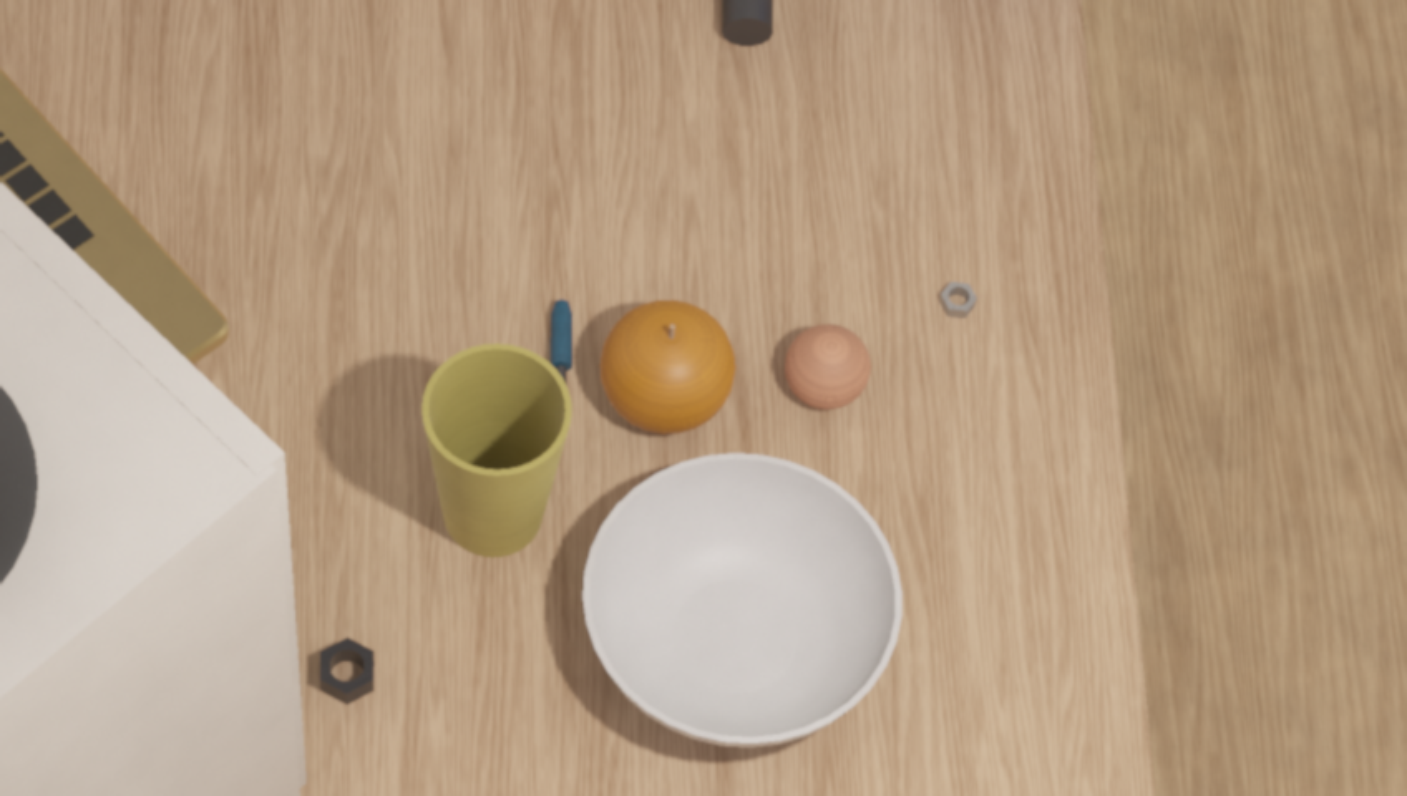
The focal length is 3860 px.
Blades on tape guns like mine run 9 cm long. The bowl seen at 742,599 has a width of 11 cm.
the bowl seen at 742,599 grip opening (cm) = 11
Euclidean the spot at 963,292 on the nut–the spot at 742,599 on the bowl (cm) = 15
